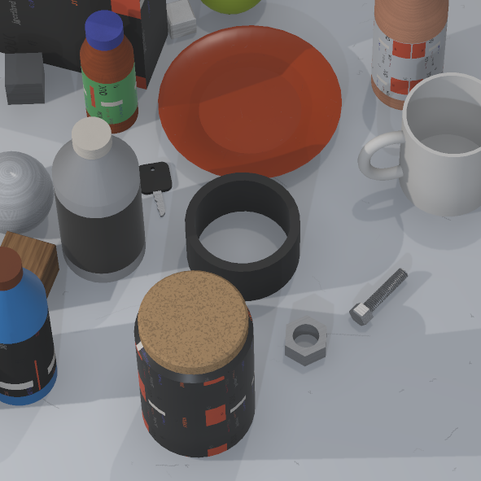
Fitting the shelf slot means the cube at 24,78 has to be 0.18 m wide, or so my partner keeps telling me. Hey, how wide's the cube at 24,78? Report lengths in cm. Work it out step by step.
Distance from the camera ≈ 232.2 cm
Edges: (5, 78), (44, 78)
Apparent size = 44 - 5 = 39 px
Focal length ≈ 2840 px
Real size = distance from the camera * apparent size / focal length = 232.2 * 39 / 2840 = 3.2 cm
